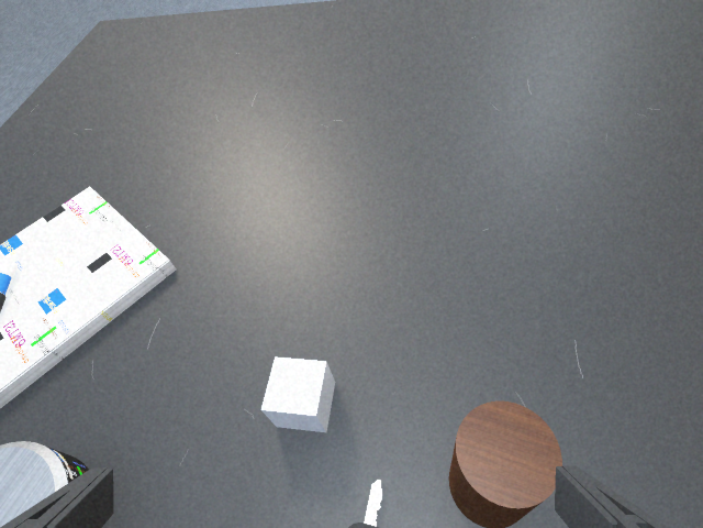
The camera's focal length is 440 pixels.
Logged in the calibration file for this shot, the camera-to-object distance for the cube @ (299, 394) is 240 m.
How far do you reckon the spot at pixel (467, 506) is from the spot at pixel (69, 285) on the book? Just about 311 mm.
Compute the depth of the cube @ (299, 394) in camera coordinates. That 240 m doesn't fit this picture. I'd estimate 239 mm.
